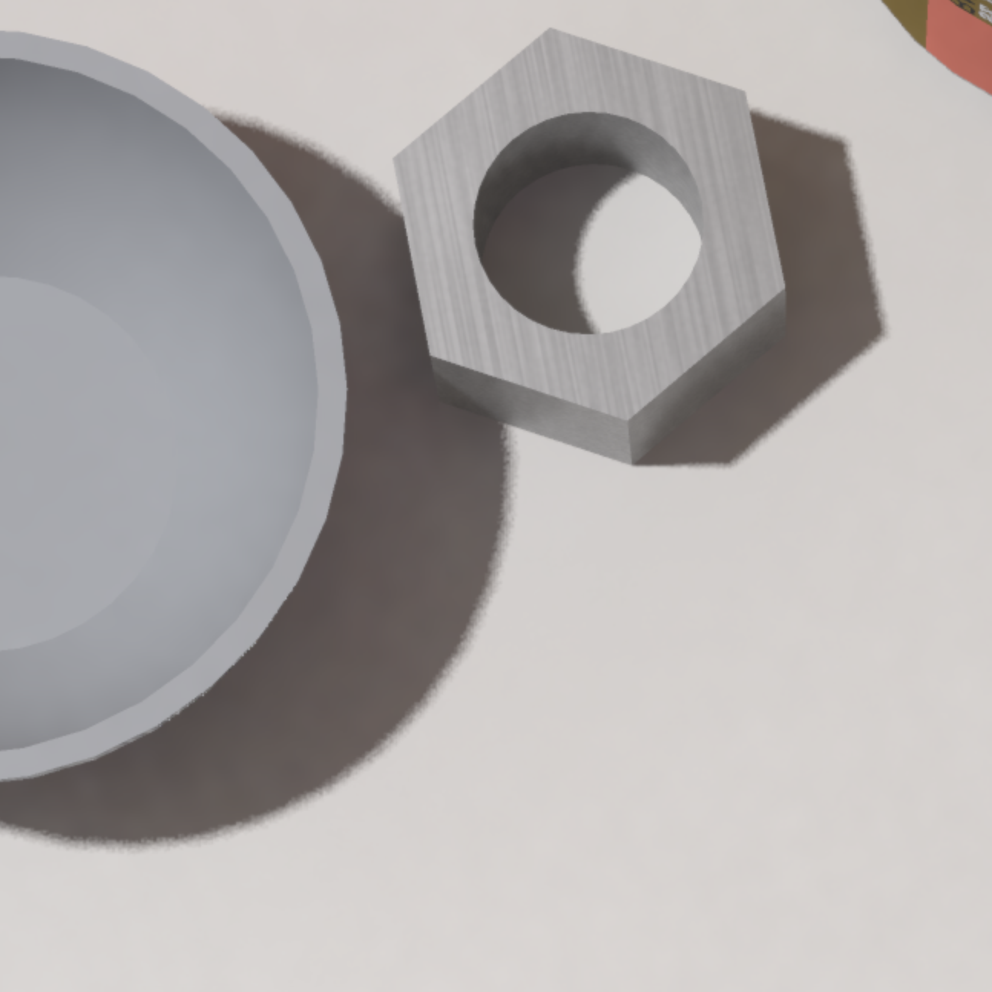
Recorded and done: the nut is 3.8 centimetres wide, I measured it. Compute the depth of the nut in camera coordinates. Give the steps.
Real size ≈ 3.8 cm, as given
Edge pixels: (415, 279), (769, 211)
Apparent size = √((769 - 415)² + (279 - 211)²) = 360 px
Focal length ≈ 7610 px
Depth = focal length · real size / apparent size = 7610 · 3.8 / 360 = 80.3 cm
